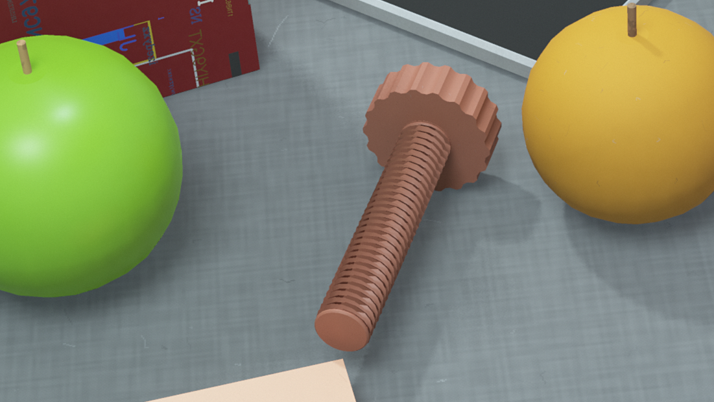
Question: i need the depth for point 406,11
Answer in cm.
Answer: 78.3 centimeters

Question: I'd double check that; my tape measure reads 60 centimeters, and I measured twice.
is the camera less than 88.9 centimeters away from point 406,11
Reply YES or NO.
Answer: YES

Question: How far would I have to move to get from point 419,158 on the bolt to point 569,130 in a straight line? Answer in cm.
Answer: 3.6 centimeters

